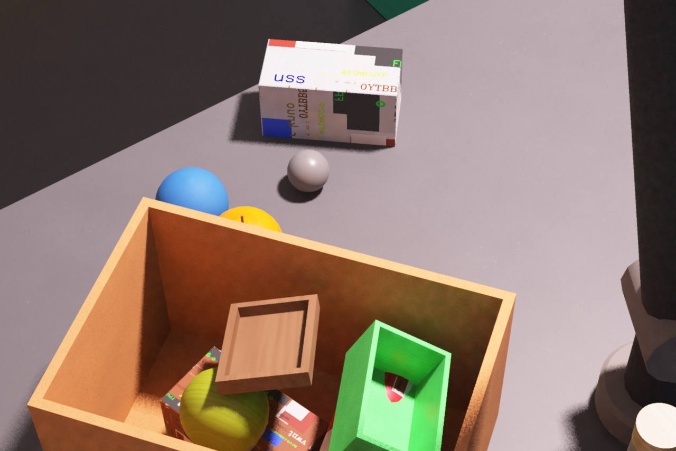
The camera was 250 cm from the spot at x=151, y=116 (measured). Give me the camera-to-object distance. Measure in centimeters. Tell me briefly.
No need to estimate: it's 250 cm.

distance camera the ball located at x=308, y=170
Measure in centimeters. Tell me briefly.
The depth is 128.8 cm.

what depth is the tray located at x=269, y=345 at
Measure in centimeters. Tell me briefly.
103.9 cm.

